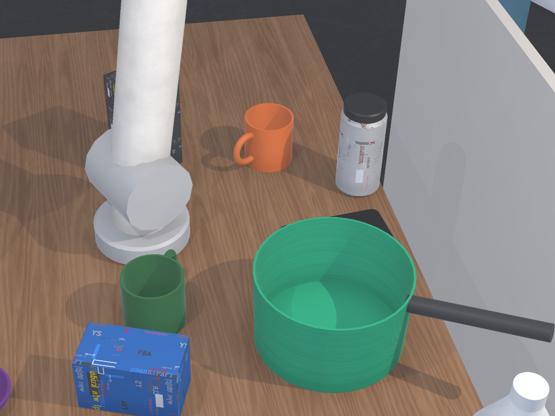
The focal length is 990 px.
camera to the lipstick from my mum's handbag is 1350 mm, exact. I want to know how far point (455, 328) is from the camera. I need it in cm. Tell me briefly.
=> Measured from the camera, point (455, 328) is 190.1 cm away.
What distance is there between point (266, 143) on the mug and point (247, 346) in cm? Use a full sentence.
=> As the crow flies, point (266, 143) on the mug to point (247, 346) is 36.5 cm.
